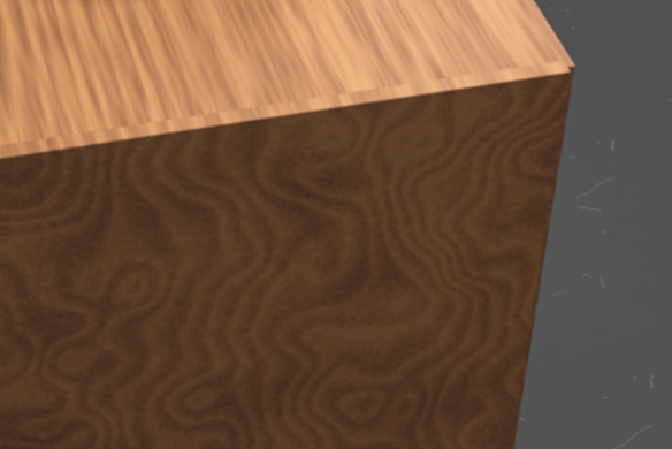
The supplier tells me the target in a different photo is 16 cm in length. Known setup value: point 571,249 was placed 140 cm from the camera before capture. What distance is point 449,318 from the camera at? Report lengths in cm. ~77.7 cm
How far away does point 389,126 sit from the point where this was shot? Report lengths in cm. ~70.2 cm
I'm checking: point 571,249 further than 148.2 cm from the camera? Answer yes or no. No
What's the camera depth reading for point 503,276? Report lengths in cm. ~77 cm
